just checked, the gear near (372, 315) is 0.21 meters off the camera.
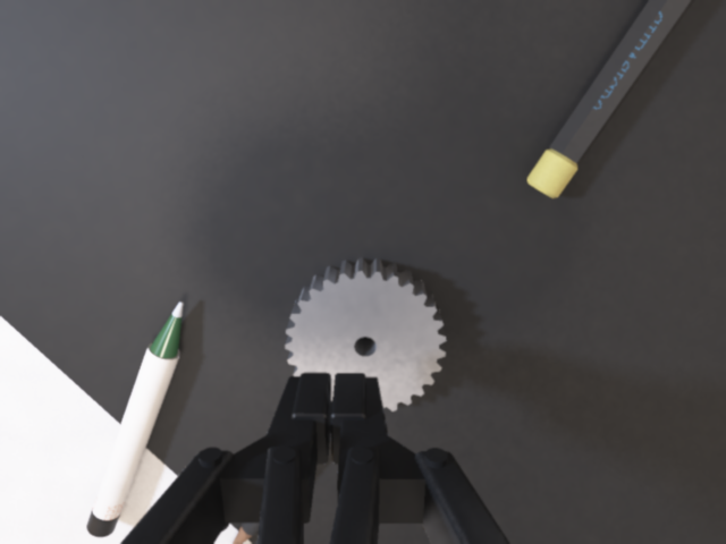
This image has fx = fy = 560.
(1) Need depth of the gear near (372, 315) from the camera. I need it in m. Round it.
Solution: 0.21
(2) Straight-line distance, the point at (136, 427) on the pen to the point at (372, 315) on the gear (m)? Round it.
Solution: 0.11
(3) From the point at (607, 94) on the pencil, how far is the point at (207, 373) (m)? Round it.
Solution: 0.19
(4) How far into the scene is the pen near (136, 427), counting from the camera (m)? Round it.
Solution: 0.23
